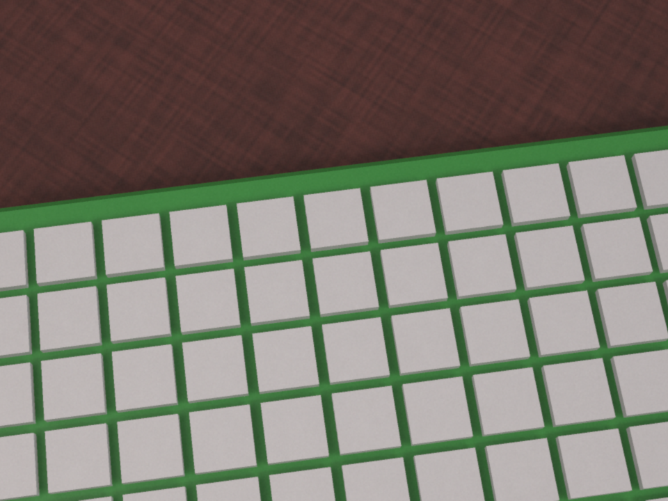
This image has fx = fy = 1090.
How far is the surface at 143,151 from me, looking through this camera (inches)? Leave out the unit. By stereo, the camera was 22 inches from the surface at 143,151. 22
